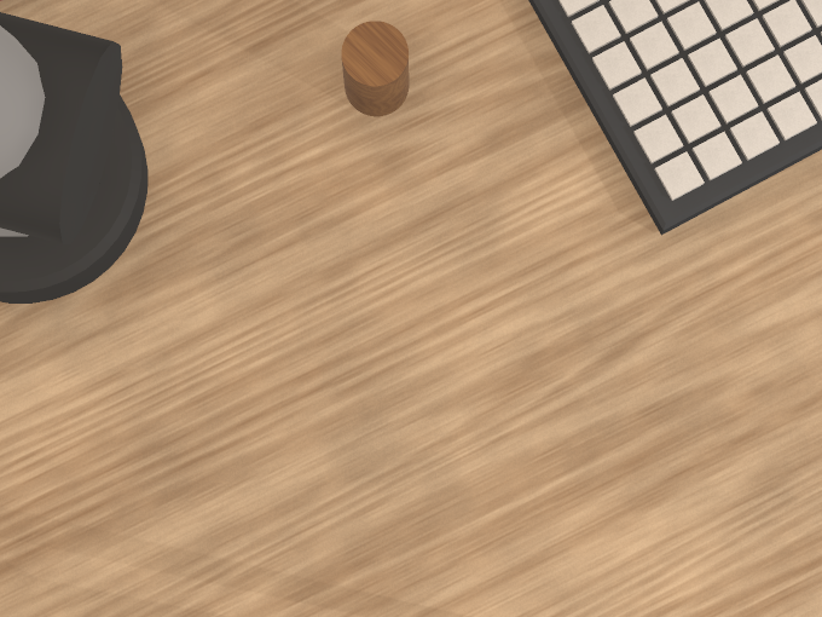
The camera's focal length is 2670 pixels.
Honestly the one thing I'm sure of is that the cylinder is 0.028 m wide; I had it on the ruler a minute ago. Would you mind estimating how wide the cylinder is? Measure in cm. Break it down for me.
True size ≈ 2.8 cm, as given
There's nothing to calculate: the width is 2.8 cm.
